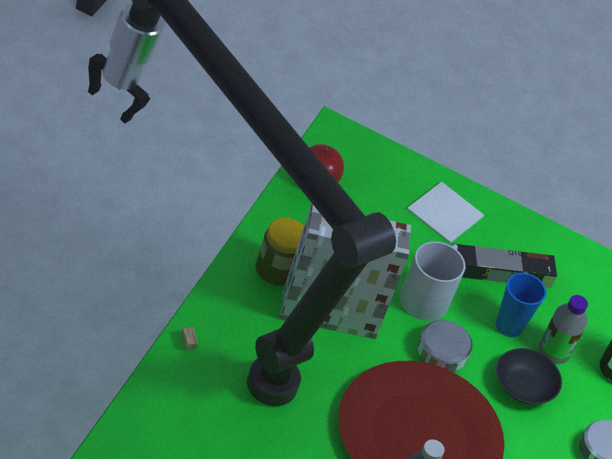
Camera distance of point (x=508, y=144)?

484 centimeters

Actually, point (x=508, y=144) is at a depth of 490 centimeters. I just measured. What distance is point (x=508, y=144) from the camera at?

490 centimeters

